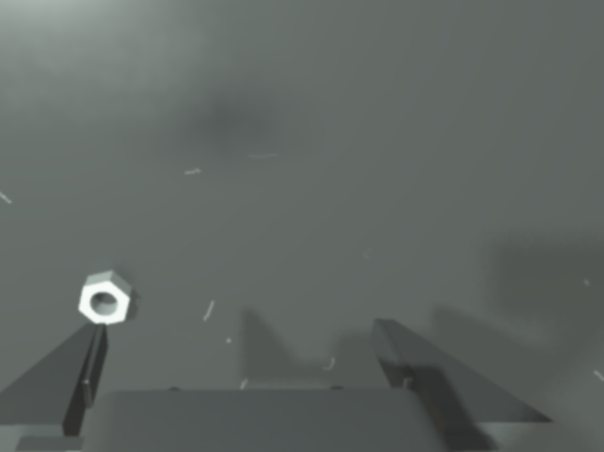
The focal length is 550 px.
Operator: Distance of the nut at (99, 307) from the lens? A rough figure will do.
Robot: 12 inches
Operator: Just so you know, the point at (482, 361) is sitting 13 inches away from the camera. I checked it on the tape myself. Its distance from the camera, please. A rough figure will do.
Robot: 13 inches
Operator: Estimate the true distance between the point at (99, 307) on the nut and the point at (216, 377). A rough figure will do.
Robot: 3 inches
